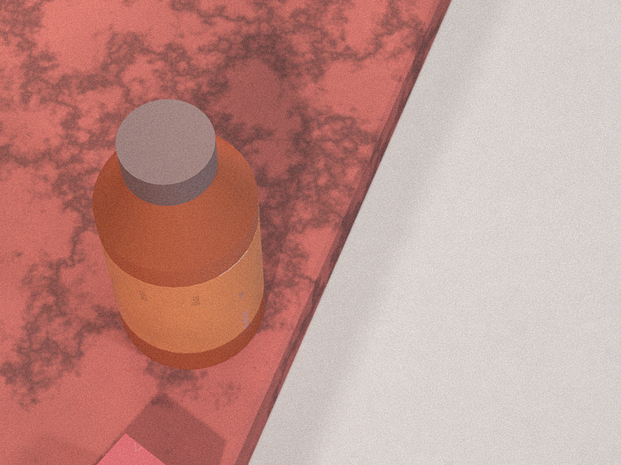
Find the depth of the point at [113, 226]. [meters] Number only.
0.482

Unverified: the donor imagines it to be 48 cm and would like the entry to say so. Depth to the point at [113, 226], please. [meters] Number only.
0.482

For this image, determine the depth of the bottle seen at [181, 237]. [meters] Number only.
0.475

